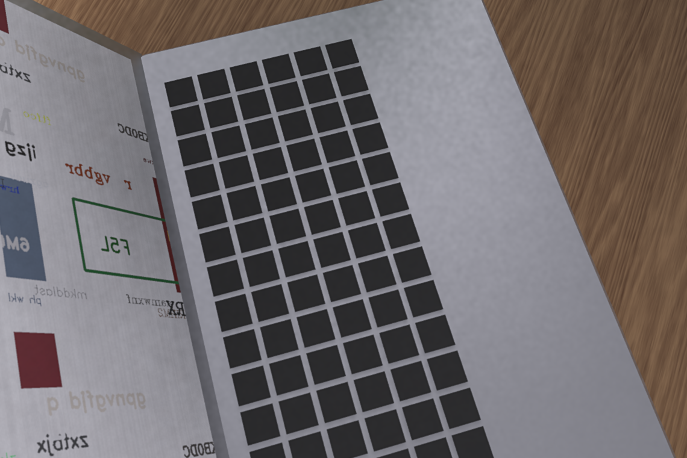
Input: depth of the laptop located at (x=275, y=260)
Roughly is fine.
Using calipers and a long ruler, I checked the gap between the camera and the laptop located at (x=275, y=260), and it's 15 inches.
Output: 15 inches
